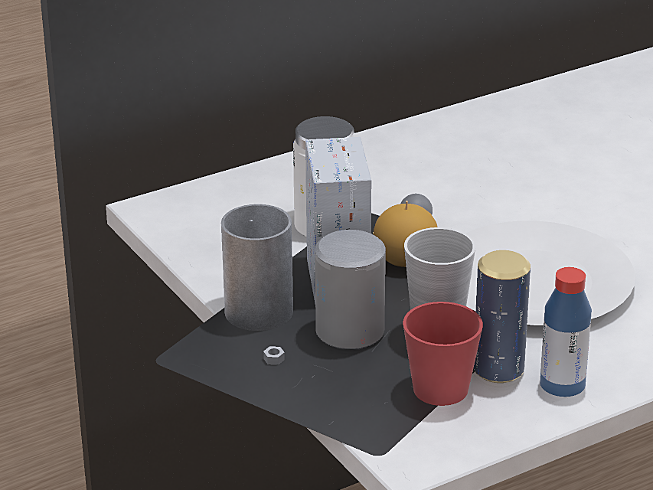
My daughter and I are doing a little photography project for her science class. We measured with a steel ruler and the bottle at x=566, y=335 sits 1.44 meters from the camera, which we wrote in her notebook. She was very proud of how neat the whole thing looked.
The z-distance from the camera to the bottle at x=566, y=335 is 1.44 meters.
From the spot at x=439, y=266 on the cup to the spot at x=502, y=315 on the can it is 0.07 meters.
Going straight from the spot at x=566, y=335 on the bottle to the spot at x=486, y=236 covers 0.24 meters.
